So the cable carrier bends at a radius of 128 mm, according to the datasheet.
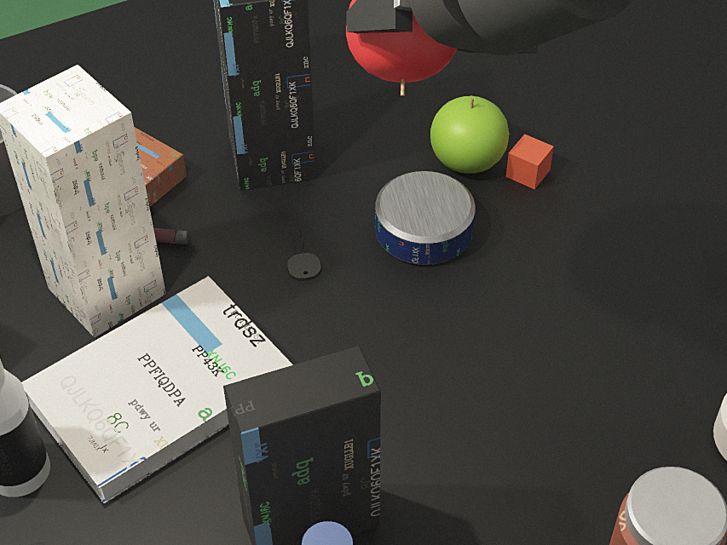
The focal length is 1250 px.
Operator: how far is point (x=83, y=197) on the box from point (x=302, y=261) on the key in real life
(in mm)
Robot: Between point (x=302, y=261) on the key and point (x=83, y=197) on the box, the distance is 219 mm.
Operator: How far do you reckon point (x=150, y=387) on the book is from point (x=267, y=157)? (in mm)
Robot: Taking depth into account, point (x=150, y=387) on the book and point (x=267, y=157) are 249 mm apart.
